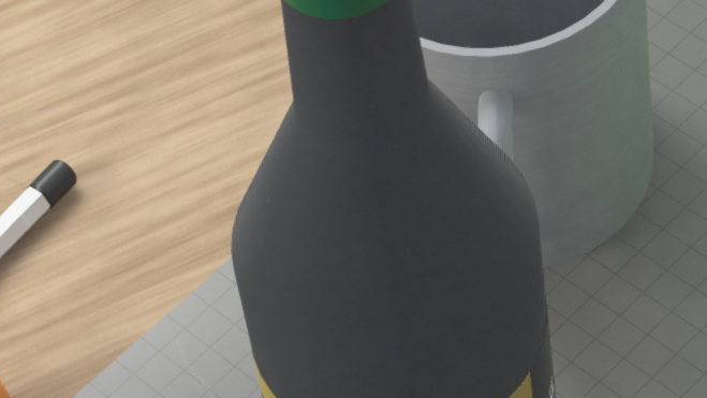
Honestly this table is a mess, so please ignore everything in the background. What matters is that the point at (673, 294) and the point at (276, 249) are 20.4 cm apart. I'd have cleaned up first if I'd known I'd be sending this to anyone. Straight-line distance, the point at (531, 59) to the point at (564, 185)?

5 cm

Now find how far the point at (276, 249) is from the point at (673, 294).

20.4 cm

